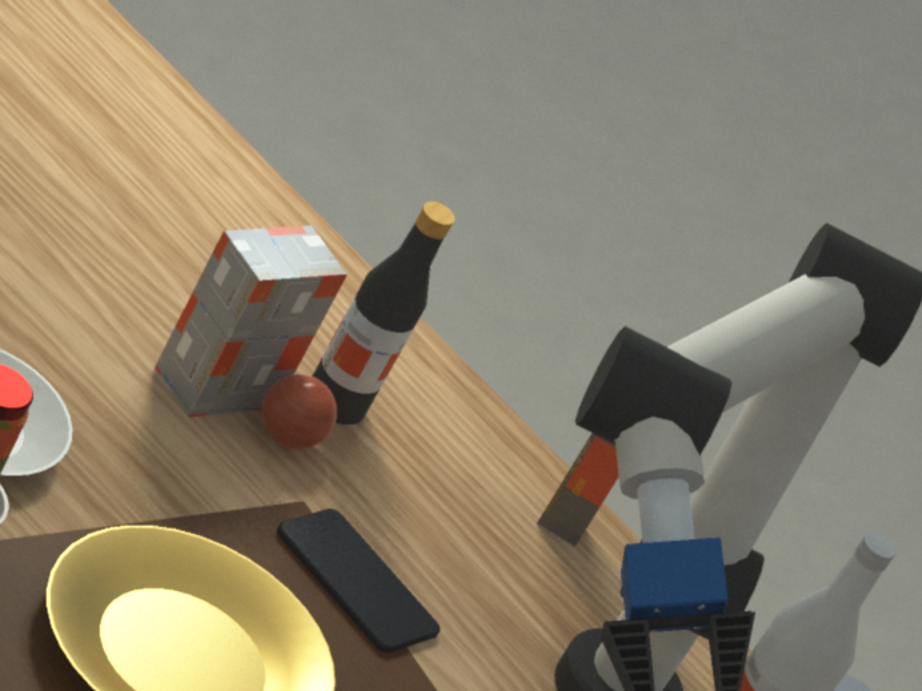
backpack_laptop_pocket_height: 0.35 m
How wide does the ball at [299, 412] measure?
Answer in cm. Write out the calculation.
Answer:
Distance: about 336.0 cm
Edges: (273, 385), (325, 437)
Span in pixels = sqrt((325 - 273)^2 + (437 - 385)^2) = 74 px
Focal length: about 3810 px
True span = distance * span in pixels / focal length = 336.0 * 74 / 3810 = 6.5 cm
